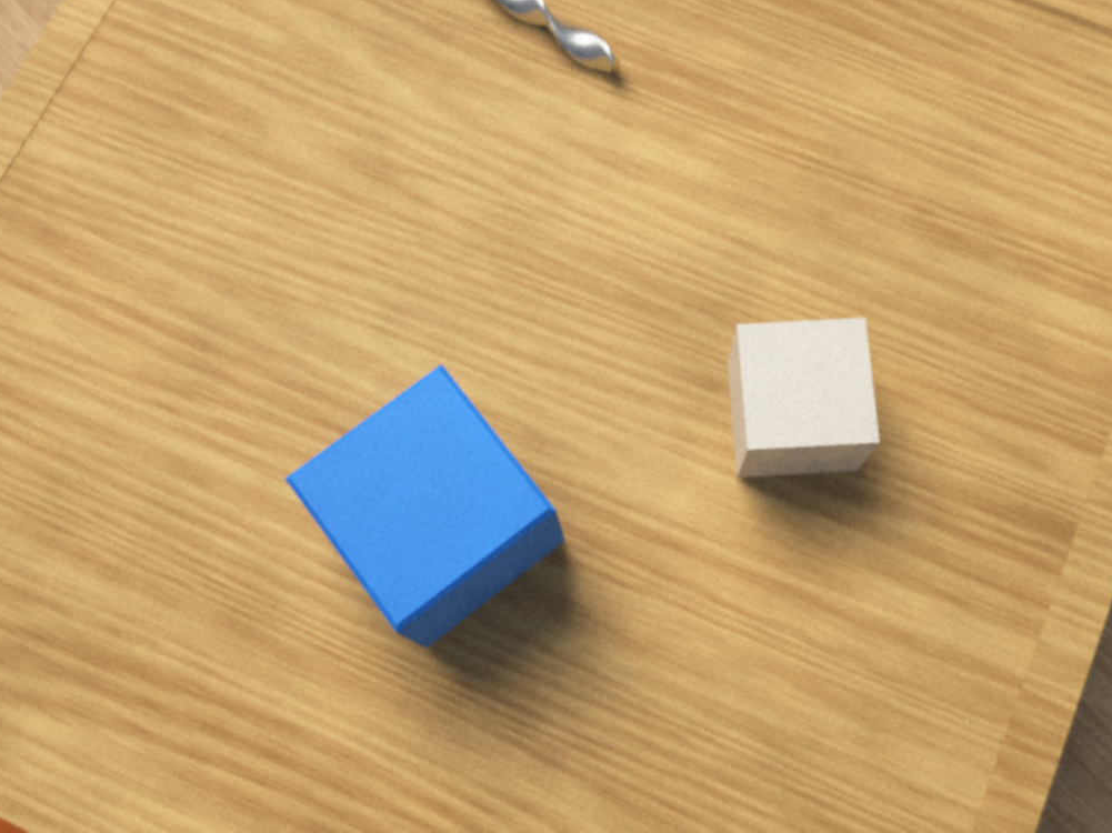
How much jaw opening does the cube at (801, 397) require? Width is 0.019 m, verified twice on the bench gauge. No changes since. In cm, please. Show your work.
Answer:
True size: about 1.9 cm (as stated)
So the width is 1.9 cm.
